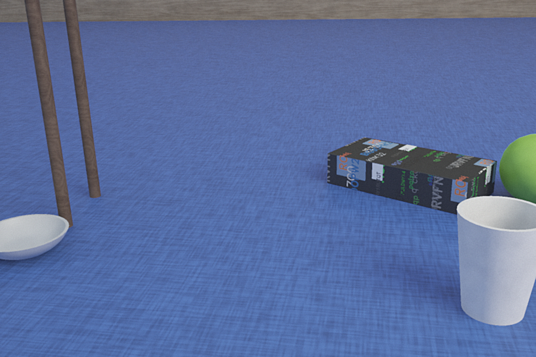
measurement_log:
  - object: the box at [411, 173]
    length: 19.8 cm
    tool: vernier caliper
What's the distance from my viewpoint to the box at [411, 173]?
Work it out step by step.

Actual size = 19.8 cm (given)
Edges: (327, 161), (493, 190)
Size in the image = √((493 − 327)² + (190 − 161)²) = 169 px
Focal length ≈ 580 px
Depth = focal length × actual size / size in the image = 580 × 19.8 / 169 = 68.0 cm
